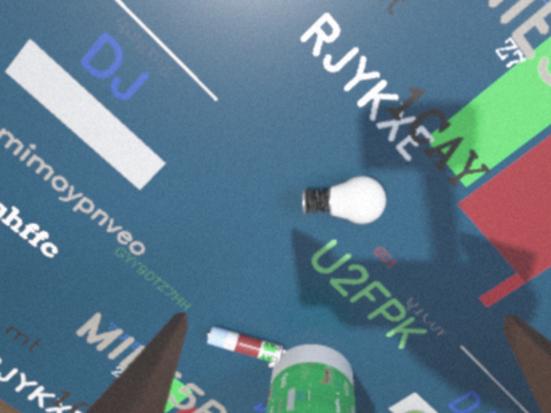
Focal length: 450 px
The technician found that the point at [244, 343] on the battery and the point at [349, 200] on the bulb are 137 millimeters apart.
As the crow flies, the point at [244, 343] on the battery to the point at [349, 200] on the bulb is 137 millimeters.
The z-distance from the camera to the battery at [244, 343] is 324 millimeters.
